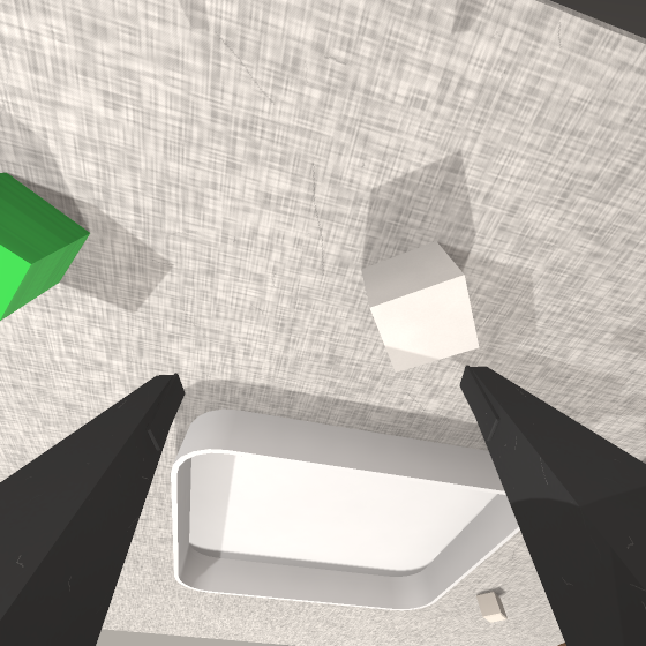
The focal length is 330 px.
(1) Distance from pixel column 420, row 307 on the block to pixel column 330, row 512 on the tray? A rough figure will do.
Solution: 26cm
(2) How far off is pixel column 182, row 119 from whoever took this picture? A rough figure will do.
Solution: 14cm
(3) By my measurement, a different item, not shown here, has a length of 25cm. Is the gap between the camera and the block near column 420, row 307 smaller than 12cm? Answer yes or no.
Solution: No
